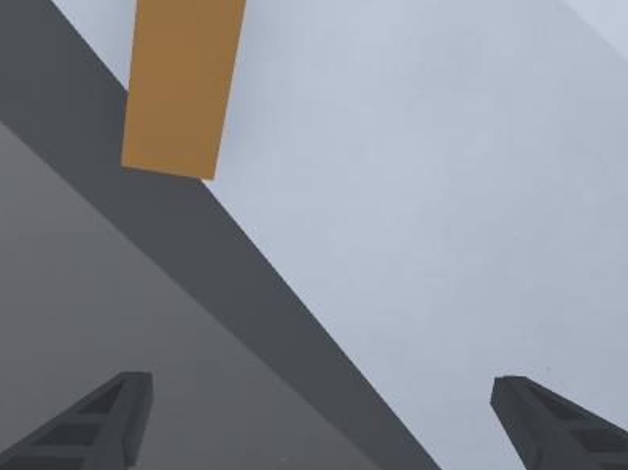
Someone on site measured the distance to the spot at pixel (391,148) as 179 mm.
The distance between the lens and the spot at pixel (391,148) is 179 mm.
